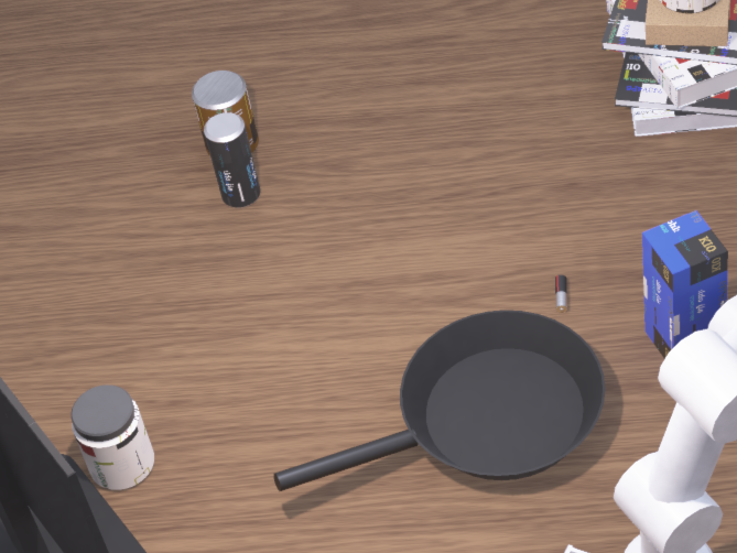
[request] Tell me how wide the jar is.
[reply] 0.08 metres
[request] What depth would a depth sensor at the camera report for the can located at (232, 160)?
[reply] 2.46 metres
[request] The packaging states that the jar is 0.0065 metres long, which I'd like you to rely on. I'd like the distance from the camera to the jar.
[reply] 2.17 metres
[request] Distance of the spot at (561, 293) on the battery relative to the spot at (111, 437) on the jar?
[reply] 0.58 metres
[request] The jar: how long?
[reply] It looks closer to 0.13 metres, so I'd double-check that 0.0065 metres.
